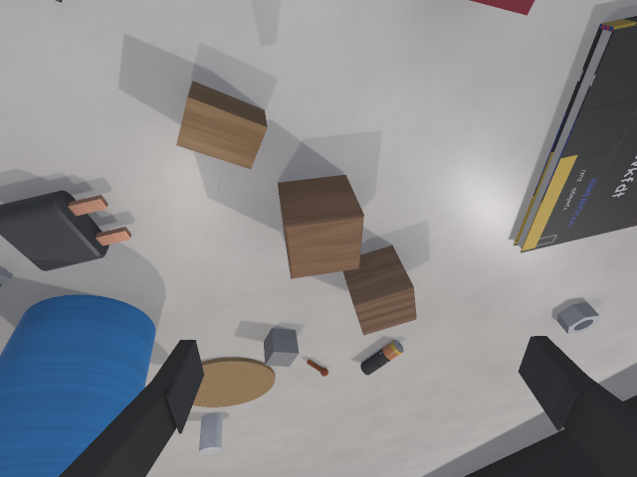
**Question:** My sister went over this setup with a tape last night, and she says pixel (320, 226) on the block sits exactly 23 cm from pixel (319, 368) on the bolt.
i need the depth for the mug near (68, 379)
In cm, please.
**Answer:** Around 18.2 cm.

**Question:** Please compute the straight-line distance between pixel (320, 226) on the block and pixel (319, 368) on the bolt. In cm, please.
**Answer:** 23 cm.

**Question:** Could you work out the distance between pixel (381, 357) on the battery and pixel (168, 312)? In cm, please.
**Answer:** Around 21.2 cm.

